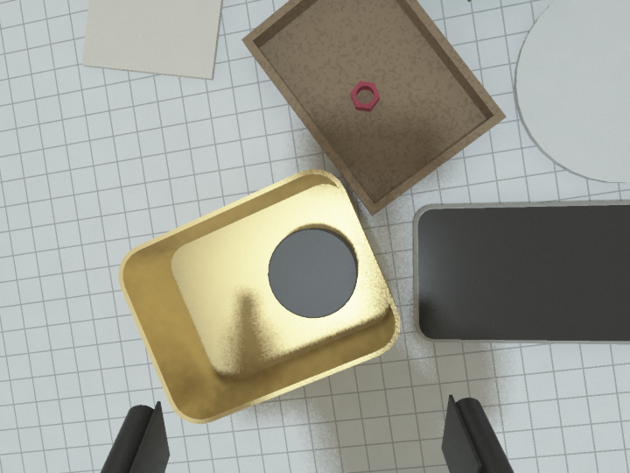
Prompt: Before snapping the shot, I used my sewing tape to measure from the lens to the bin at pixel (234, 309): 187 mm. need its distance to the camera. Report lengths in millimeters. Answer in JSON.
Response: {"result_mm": 187}

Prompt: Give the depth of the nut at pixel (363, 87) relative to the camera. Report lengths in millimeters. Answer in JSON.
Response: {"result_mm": 175}

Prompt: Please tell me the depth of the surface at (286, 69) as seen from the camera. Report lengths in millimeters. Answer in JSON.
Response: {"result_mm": 182}

